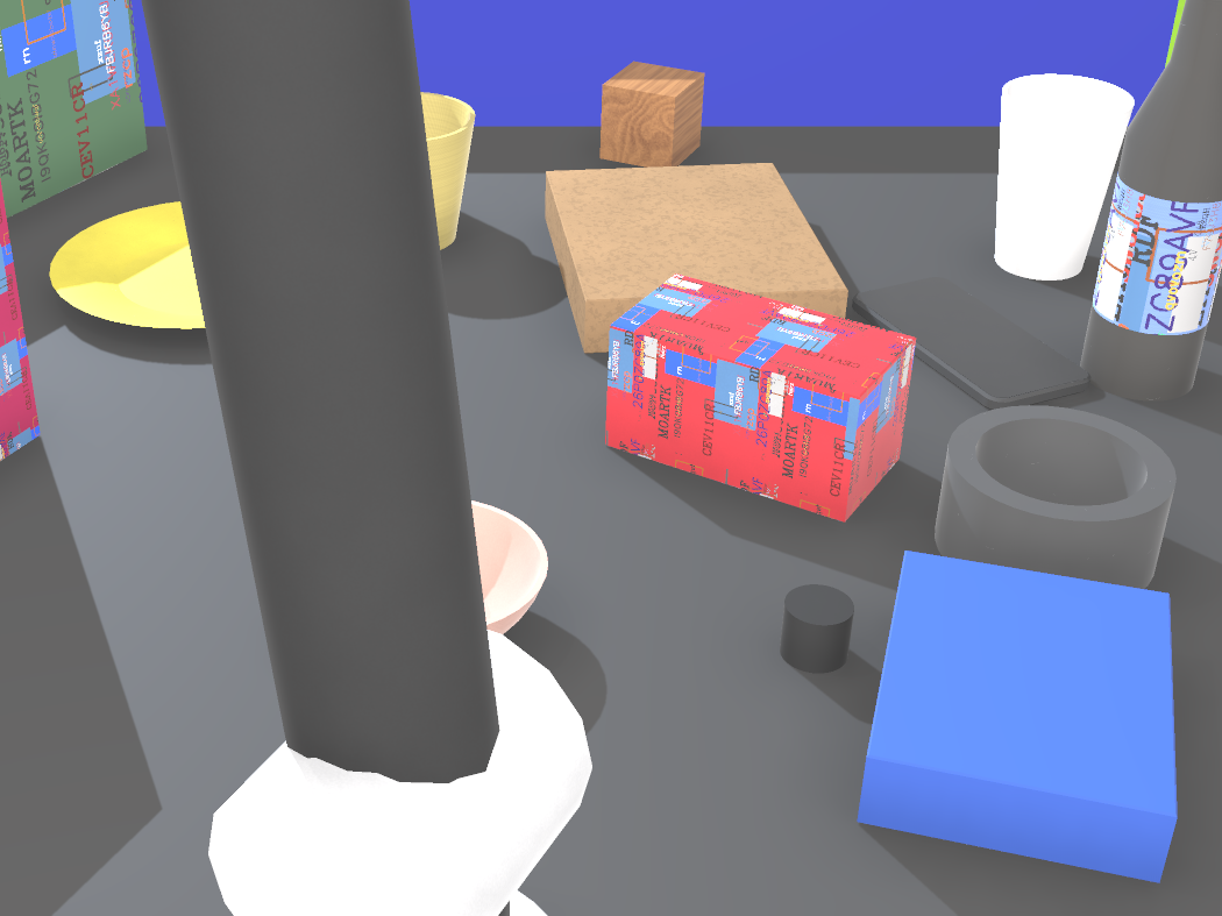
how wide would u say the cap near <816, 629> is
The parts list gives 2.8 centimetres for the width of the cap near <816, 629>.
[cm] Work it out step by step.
Physical span ≈ 2.8 cm (your figure)
No estimate is needed, so the answer is 2.8 cm.
